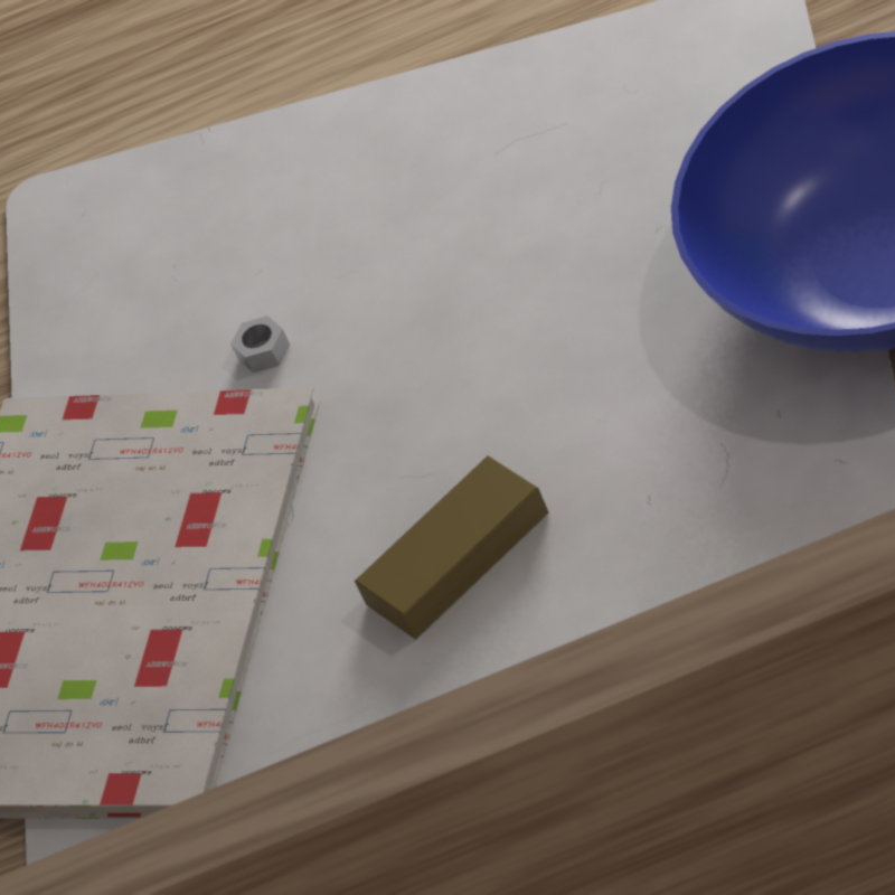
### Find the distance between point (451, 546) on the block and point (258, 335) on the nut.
0.16 m

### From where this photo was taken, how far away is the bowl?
1.55 m

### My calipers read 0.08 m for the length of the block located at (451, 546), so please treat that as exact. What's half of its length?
0.04 m

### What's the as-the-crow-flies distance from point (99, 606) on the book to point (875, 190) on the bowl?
0.37 m

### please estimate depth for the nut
1.69 m

